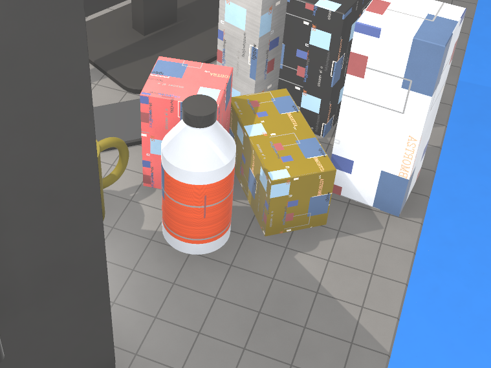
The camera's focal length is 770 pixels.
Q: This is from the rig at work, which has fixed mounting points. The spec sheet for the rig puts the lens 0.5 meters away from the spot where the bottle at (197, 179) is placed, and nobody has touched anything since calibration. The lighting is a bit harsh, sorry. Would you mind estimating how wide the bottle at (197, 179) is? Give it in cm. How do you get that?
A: Depth ≈ 50.0 cm (given)
Edges: (161, 174), (234, 174)
Size in pixels = 234 - 161 = 73 px
True size = depth * size in pixels / focal length = 50.0 * 73 / 770 = 4.7 cm
